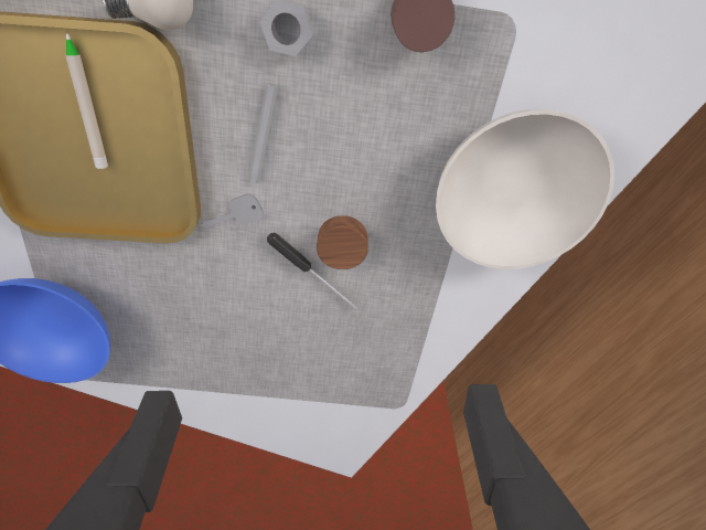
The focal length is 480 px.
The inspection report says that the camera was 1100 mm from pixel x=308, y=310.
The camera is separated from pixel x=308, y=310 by 1100 mm.
